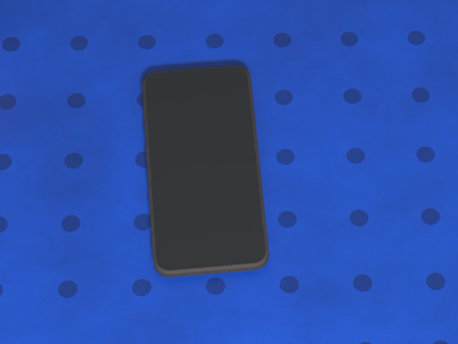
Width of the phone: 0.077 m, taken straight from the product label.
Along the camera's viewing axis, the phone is 1.088 m out.
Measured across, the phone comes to 0.077 m.
